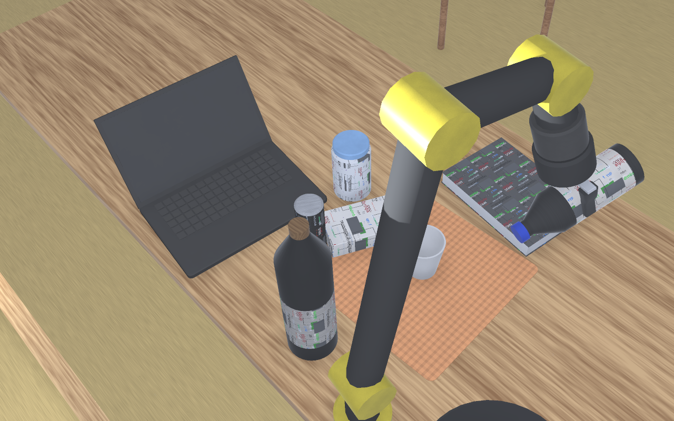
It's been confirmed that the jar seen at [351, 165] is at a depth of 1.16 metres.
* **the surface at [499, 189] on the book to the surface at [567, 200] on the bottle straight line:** 0.34 metres.
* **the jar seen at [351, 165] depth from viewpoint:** 1.16 metres.
